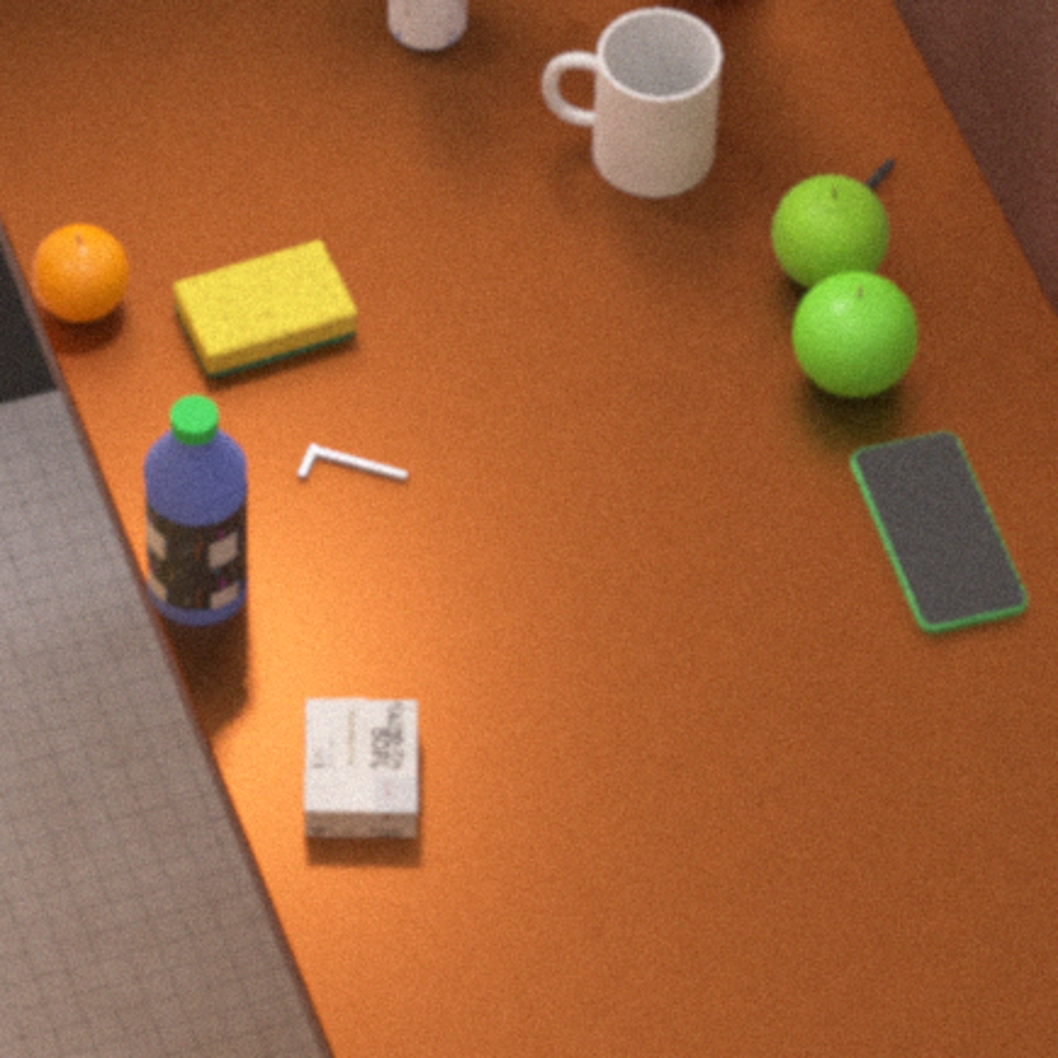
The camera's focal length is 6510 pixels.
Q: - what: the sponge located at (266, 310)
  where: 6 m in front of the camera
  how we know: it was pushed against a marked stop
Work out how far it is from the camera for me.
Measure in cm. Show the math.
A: Distance from the camera ≈ 600.0 cm (your figure)
There's nothing to calculate: the depth is 600.0 cm.
